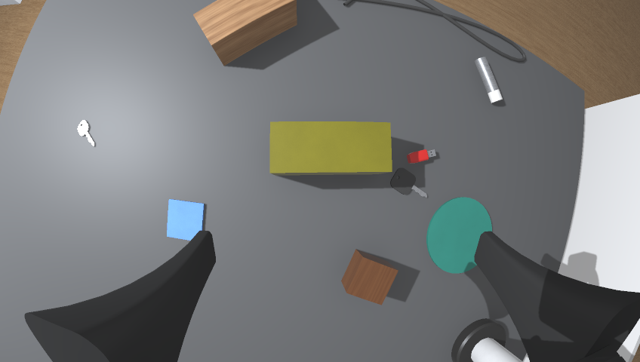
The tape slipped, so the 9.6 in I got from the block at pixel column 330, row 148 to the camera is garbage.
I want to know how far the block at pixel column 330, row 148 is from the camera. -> roughly 11.2 in
